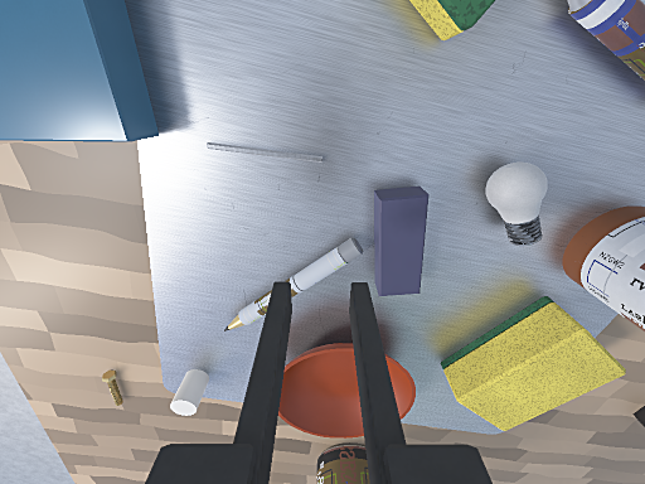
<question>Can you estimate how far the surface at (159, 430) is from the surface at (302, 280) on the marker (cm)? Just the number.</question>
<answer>26.4</answer>
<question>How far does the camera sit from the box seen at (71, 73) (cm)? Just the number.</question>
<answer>11.2</answer>
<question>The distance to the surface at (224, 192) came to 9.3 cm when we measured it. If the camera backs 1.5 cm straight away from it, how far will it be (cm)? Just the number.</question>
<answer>10.8</answer>
